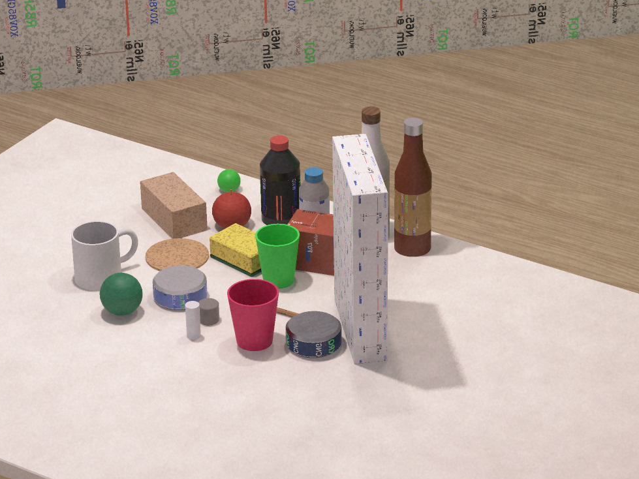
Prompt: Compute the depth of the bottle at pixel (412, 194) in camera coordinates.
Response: Around 3.6 meters.

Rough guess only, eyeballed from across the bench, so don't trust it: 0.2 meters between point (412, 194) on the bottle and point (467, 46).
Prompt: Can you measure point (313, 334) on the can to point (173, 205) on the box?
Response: 0.4 meters

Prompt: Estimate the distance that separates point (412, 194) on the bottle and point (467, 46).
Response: It comes to 2.8 meters.

